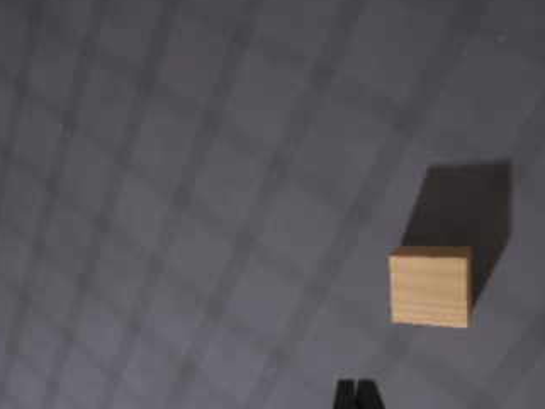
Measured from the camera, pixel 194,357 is 0.22 m away.
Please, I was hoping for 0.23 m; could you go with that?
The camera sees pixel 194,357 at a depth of 0.22 m.
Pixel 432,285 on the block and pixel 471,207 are 0.03 m apart.
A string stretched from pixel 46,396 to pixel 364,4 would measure 0.28 m.
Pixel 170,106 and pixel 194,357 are 0.12 m apart.
